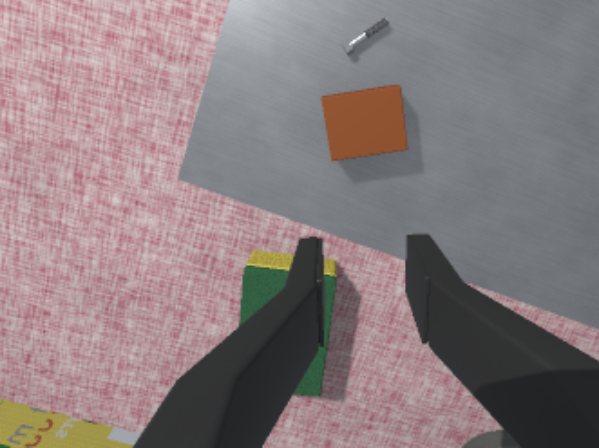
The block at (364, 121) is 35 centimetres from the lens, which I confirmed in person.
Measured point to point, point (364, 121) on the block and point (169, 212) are 22.3 centimetres apart.
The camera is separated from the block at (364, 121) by 35 centimetres.
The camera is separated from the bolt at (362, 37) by 34.7 centimetres.
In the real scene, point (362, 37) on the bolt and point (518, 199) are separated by 22.4 centimetres, point to point.
